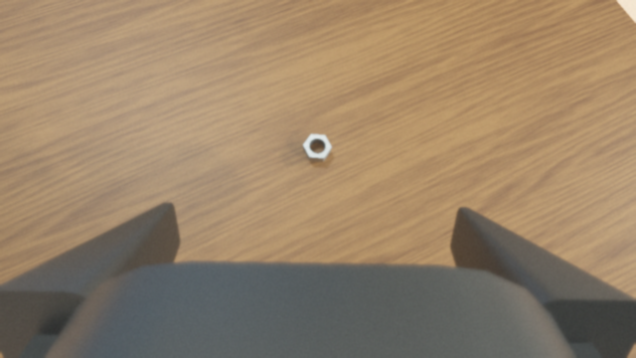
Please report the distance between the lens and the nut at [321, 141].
17.5 cm
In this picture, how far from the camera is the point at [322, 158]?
17.1 cm
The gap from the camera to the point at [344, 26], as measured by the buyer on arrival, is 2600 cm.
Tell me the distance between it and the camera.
It looks closer to 19.8 cm, so I'd double-check that 2600 cm.
